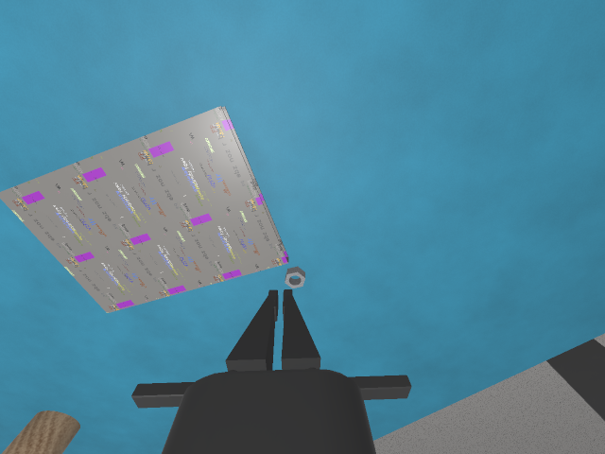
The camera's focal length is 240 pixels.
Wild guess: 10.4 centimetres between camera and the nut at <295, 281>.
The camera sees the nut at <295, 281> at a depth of 21.1 centimetres.
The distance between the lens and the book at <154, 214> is 17.7 centimetres.
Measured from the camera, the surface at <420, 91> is 14.9 centimetres away.
